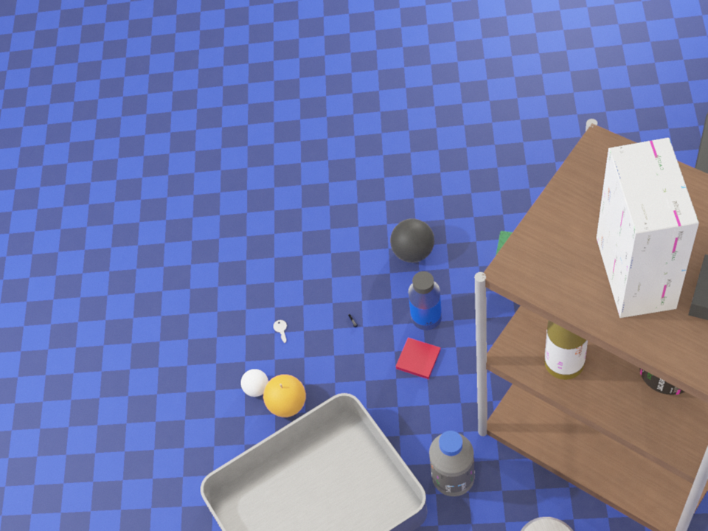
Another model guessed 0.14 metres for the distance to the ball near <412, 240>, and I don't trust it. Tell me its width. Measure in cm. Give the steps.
Depth ~ 183.8 cm
Endpoints: (390, 240), (434, 240)
Size in the image = 434 - 390 = 44 px
Focal length ~ 1230 px
Physical size = depth * size in the image / focal length = 183.8 * 44 / 1230 = 6.6 cm
